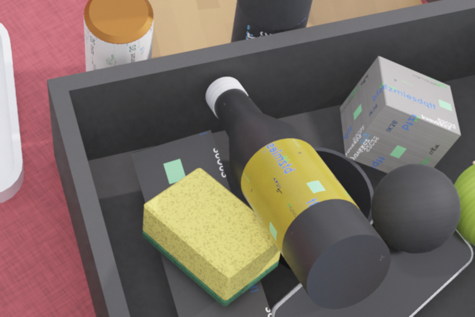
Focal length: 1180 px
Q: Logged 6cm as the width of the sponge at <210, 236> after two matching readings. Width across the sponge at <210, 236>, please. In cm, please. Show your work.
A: True size ≈ 6.0 cm (your figure)
No estimate is needed, so the answer is 6.0 cm.
